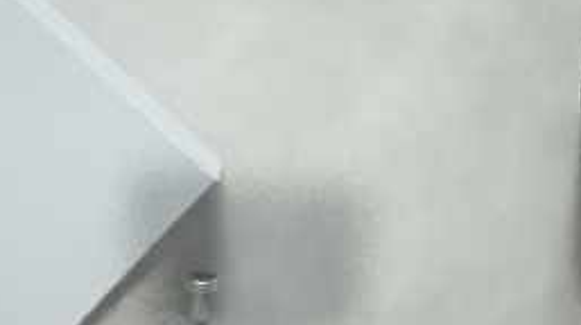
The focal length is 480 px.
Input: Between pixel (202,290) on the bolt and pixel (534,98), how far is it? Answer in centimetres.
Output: 11.6 centimeters
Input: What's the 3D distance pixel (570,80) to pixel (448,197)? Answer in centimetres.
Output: 5.9 centimeters
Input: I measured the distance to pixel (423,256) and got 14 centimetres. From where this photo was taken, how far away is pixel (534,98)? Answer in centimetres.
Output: 13.5 centimeters
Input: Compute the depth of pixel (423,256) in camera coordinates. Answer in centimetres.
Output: 14 centimeters
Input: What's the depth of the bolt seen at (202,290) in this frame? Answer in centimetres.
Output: 12.3 centimeters
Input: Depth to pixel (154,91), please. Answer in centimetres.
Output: 12.1 centimeters
